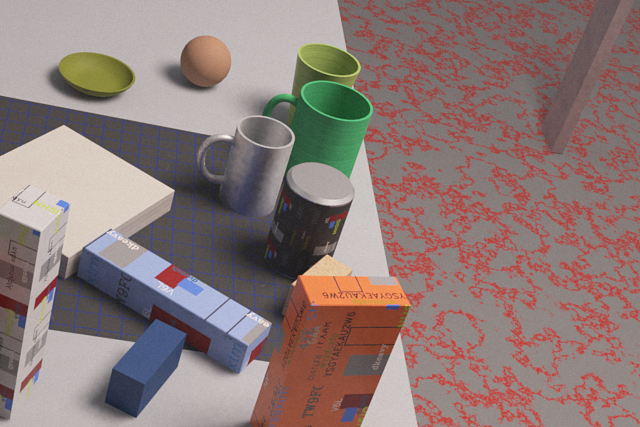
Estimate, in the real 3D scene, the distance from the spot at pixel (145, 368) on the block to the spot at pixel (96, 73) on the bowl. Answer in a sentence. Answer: My estimate is 566 millimetres.
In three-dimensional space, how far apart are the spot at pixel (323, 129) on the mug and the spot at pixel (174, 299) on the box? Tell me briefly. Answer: 329 millimetres or so.
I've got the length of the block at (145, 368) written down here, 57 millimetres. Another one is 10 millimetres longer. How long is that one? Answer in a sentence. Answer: Going by the figure you gave, it's 67 millimetres.
